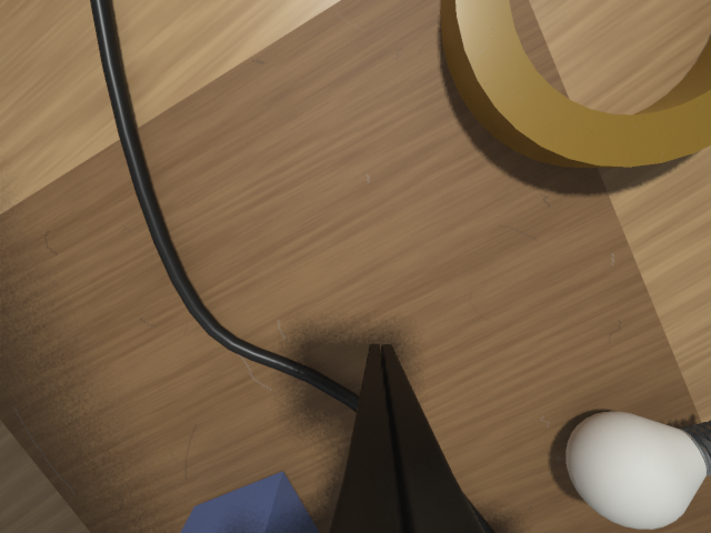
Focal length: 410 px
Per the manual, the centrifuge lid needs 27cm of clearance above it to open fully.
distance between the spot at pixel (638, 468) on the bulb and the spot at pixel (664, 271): 7.1cm.
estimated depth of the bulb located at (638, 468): 13.4cm.
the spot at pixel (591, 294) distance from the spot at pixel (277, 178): 12.7cm.
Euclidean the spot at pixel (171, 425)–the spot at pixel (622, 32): 22.8cm.
